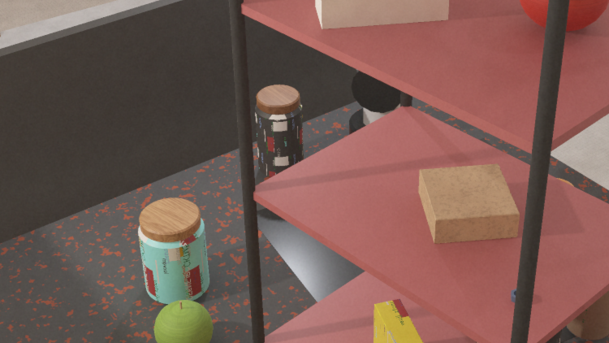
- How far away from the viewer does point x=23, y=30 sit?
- about 91.5 inches
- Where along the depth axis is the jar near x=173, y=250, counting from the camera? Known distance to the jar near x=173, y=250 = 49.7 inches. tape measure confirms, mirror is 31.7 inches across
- 49.7 inches
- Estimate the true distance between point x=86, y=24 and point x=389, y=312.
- about 23.8 inches
